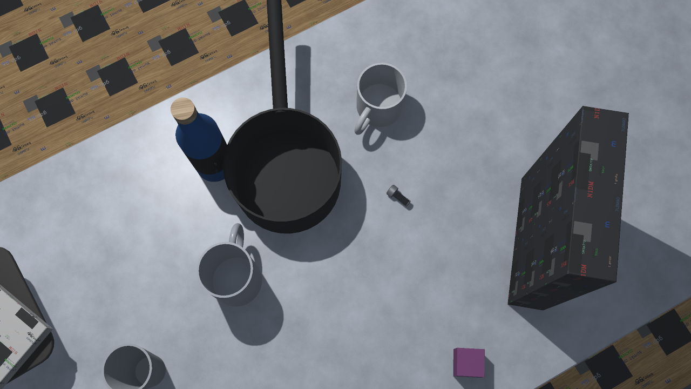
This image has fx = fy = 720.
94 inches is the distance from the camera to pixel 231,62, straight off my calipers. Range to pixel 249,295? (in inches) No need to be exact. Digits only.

53

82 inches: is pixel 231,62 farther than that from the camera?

yes

